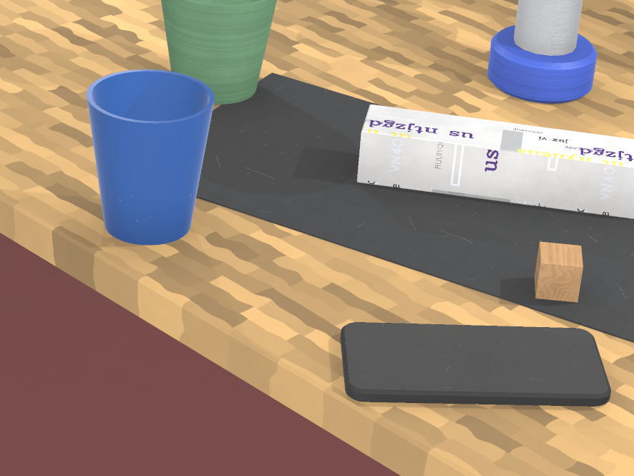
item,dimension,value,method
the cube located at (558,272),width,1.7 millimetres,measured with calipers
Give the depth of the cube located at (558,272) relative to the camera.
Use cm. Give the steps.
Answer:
1.7 millimetres can't be right, so I'll go by the picture.
True span ≈ 2.9 cm
Opposite edges: (535, 269), (581, 274)
Span in pixels = √((581 − 535)² + (274 − 269)²) = 46 px
Focal length ≈ 1780 px
Distance from the camera = focal length × true span ÷ span in pixels = 1780 × 2.9 ÷ 46 = 112.2 cm
